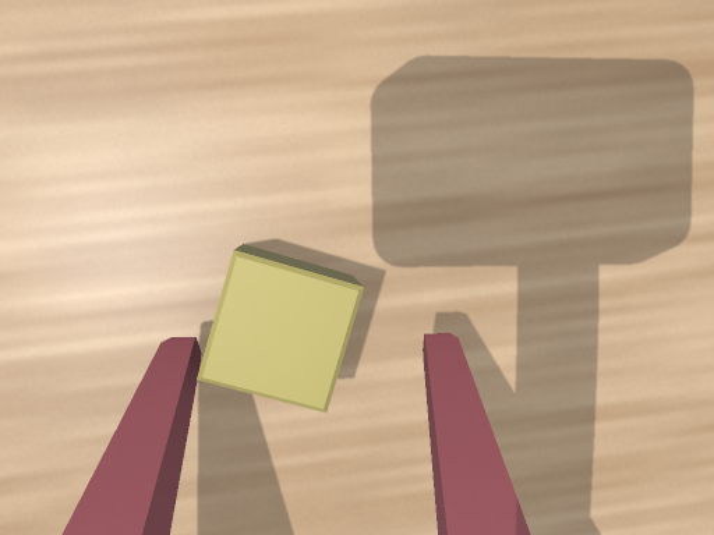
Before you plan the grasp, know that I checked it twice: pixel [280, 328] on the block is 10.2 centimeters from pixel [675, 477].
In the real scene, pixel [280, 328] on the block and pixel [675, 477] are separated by 10.2 centimeters, point to point.
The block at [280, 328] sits 11 centimeters from the camera.
